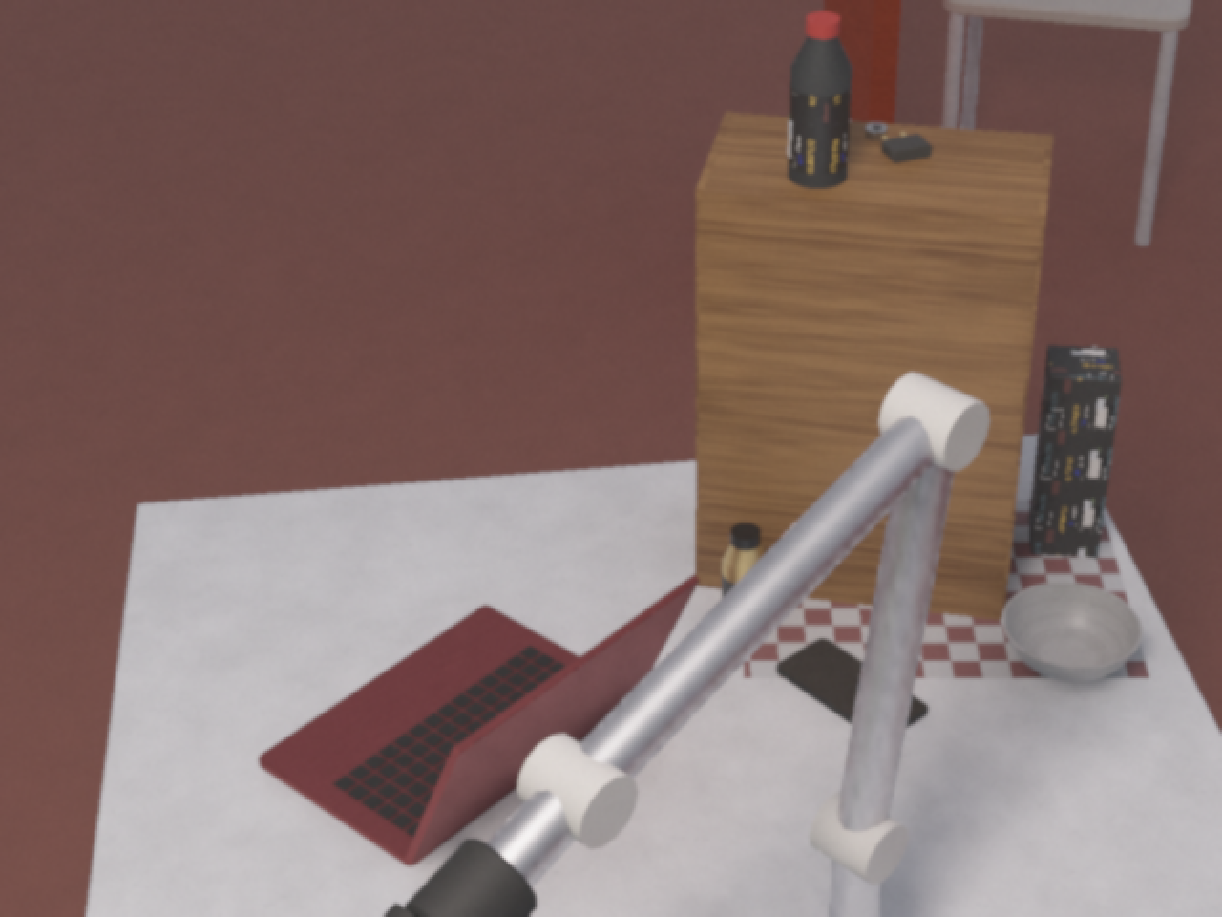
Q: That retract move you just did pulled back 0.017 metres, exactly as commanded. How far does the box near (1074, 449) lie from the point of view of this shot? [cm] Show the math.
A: Real size: about 7.3 cm
Edges: (1038, 447), (1110, 455)
Size in the image = sqrt((1110 - 1038)^2 + (455 - 447)^2) = 72 px
Focal length: about 2170 px
Depth = focal length * real size / size in the image = 2170 * 7.3 / 72 = 220.0 cm
